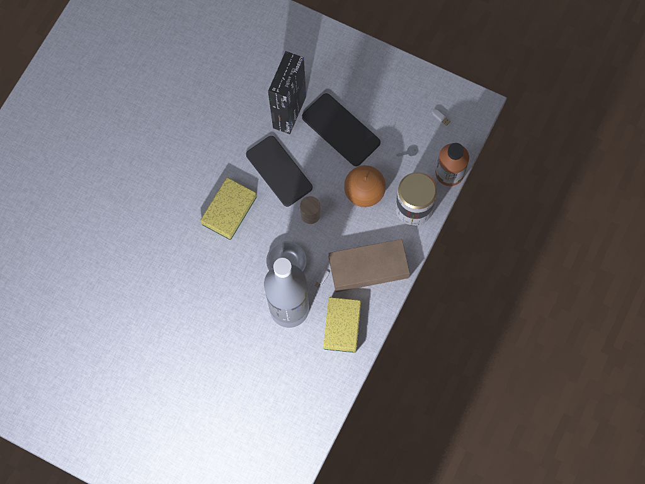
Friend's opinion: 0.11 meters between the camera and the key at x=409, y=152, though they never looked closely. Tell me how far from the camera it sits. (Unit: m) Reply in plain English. The z-distance from the camera to the key at x=409, y=152 is 2.27 metres.
